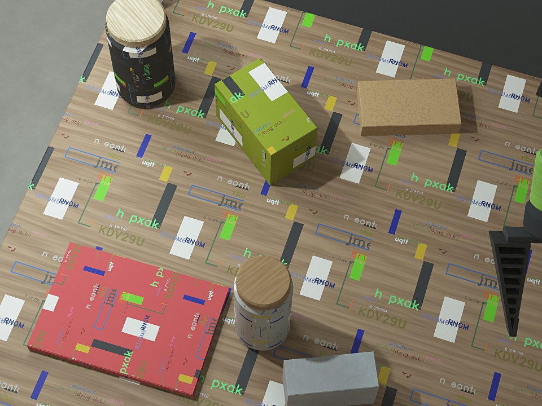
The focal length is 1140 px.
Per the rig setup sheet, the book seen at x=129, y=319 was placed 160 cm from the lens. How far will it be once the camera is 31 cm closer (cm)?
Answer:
129 cm.
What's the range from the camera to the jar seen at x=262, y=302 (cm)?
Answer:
About 144 cm.
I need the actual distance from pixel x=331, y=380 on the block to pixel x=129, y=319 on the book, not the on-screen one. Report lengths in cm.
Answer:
About 30 cm.
